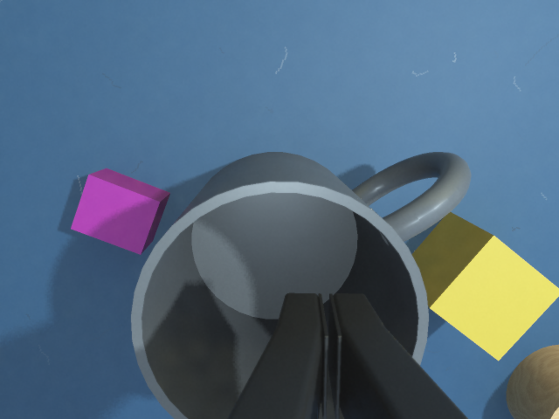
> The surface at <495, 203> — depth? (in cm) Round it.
23
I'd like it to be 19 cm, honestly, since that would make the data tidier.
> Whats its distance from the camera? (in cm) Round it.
23
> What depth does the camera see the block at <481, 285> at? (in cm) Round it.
19
